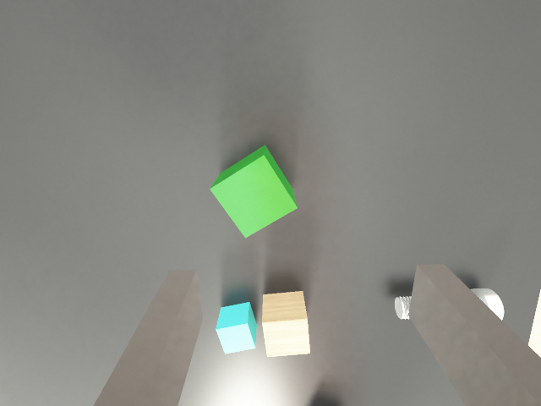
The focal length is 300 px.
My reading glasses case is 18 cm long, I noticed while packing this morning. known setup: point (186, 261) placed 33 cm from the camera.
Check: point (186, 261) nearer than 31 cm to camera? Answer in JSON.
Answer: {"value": false}
